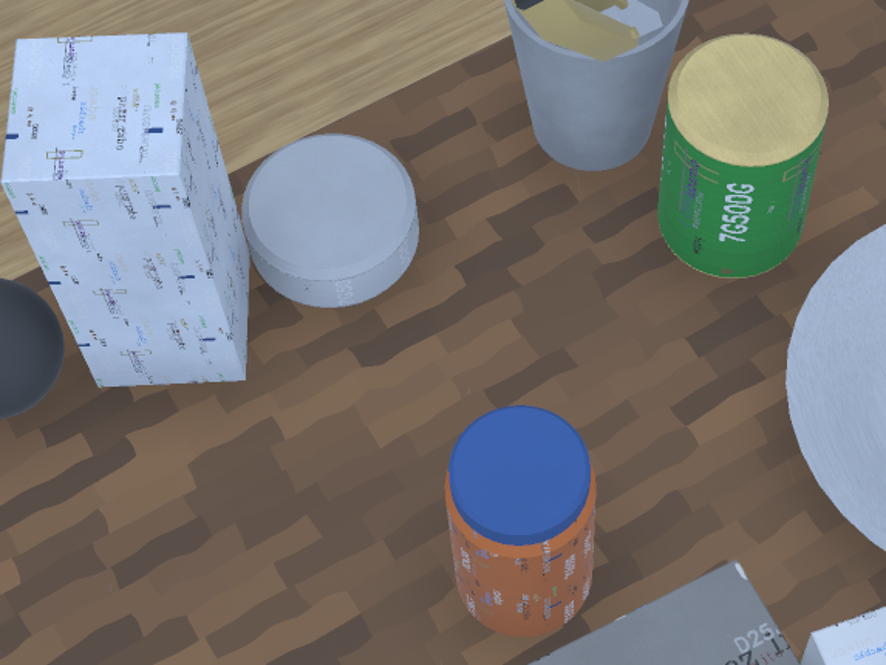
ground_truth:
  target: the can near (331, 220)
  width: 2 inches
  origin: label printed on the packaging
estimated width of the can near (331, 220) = 2 inches
